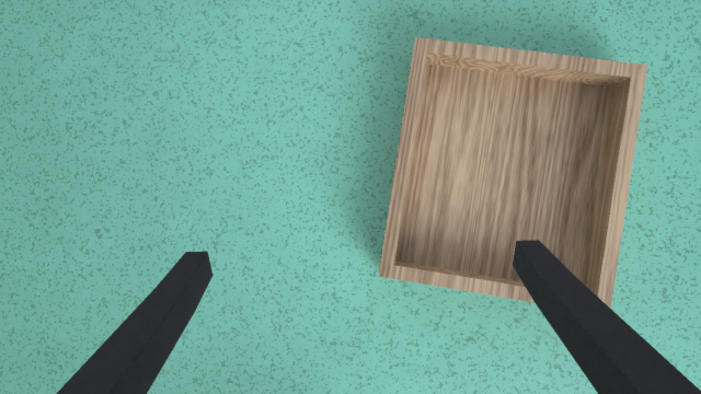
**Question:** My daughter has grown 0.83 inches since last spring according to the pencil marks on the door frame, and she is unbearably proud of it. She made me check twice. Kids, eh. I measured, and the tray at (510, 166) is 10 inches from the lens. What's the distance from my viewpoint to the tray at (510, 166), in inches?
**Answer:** 10 inches

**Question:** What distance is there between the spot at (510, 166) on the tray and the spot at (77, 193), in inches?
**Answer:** 11 inches

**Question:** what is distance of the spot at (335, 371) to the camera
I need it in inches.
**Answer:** 10 inches

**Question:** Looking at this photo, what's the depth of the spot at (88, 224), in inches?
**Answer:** 11 inches

